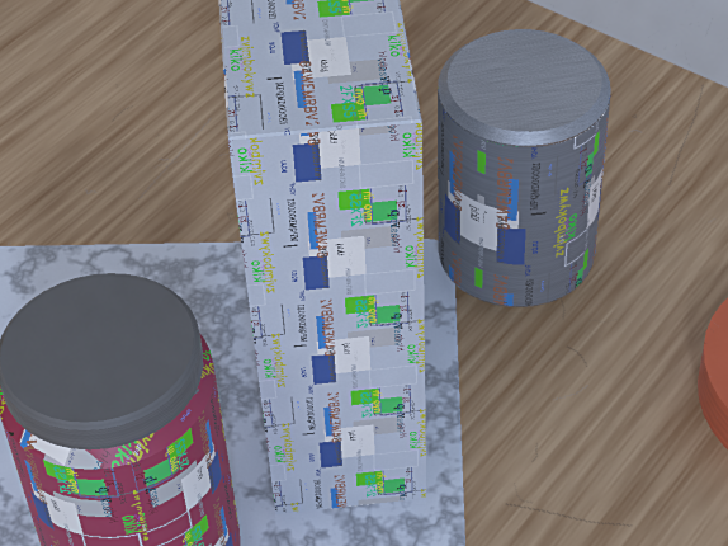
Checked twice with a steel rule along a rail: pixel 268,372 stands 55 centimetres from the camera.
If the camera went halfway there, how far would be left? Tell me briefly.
That comes to 27.5 centimetres.
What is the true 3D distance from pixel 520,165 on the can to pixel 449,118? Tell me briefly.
Straight line: 3.1 centimetres.
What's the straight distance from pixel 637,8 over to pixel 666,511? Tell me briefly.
It comes to 108.6 centimetres.
